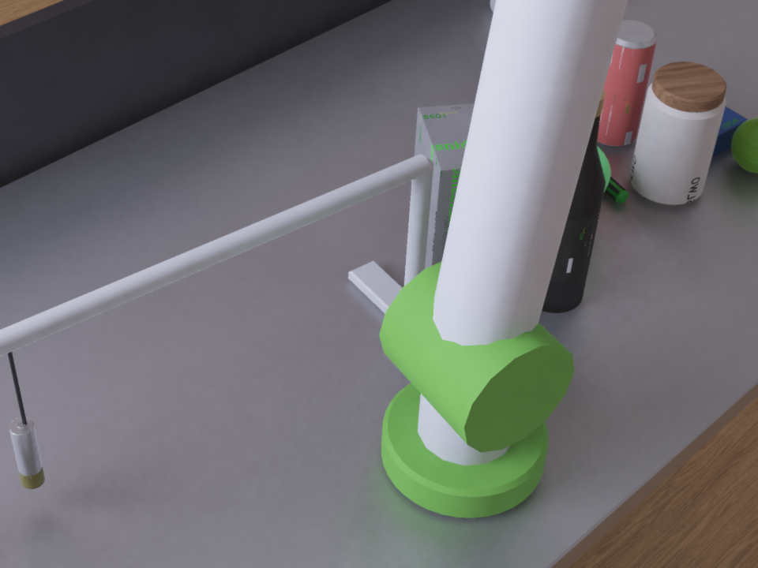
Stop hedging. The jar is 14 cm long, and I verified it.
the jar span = 14 cm
